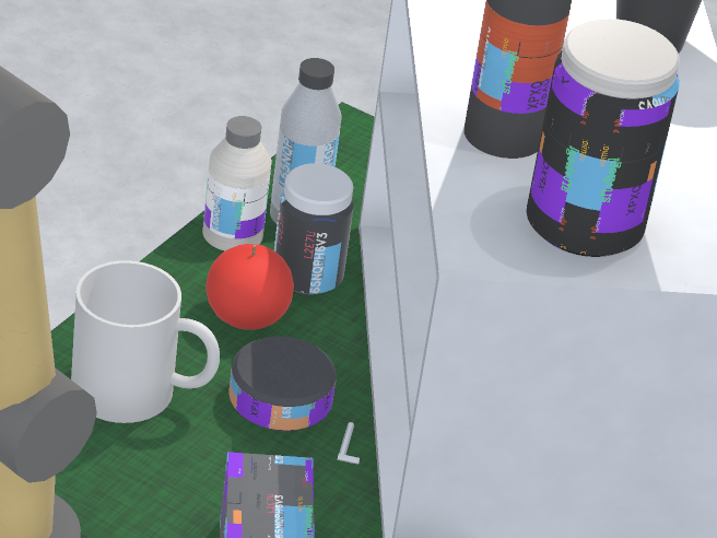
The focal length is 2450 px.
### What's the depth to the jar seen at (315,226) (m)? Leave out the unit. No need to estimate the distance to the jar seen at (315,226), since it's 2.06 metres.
2.06

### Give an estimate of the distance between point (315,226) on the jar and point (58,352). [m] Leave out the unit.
0.24

